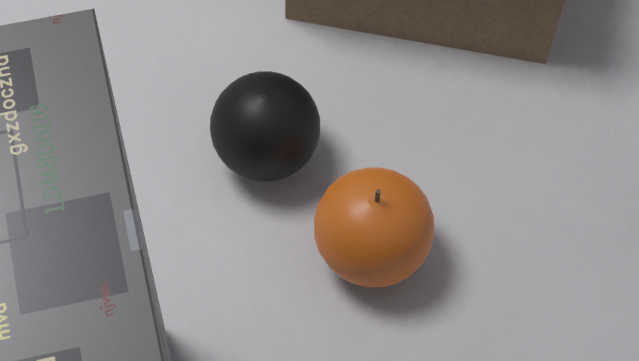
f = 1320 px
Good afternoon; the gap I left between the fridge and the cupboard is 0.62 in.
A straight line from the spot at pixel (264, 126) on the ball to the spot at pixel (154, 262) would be 3.8 in long.
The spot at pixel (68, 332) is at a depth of 15.2 in.
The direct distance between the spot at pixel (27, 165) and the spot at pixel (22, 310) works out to 2 in.
